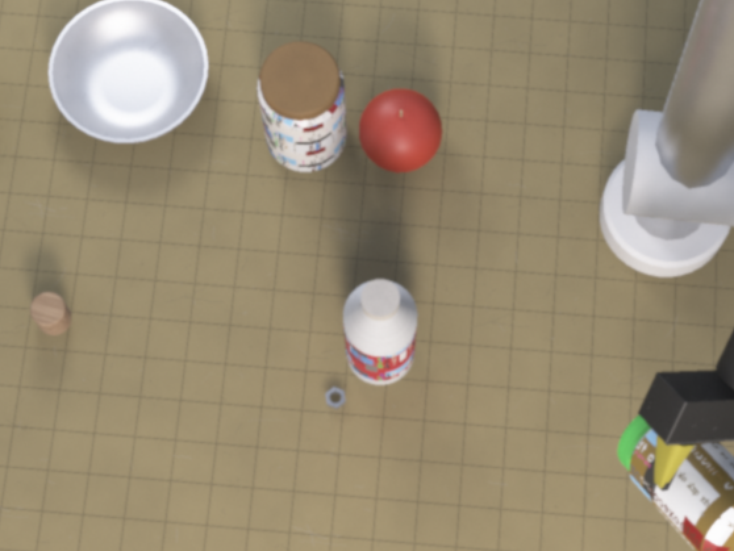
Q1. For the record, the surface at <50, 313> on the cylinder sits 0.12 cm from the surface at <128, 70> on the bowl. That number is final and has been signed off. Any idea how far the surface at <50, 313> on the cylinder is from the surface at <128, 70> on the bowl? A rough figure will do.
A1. About 25 cm, going by the photo. Is 0.12 cm a typo?

